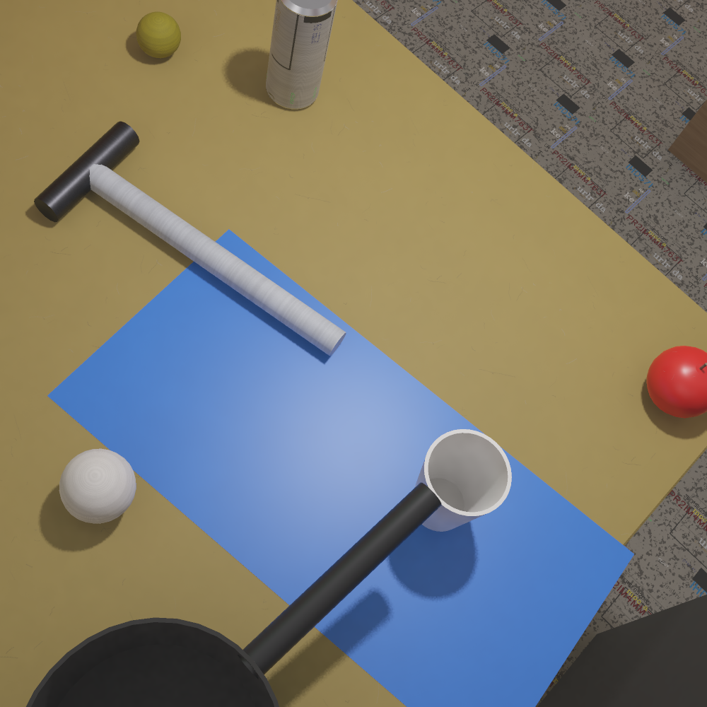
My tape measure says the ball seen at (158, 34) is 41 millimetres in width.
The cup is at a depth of 779 millimetres.
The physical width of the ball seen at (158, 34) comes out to 41 millimetres.
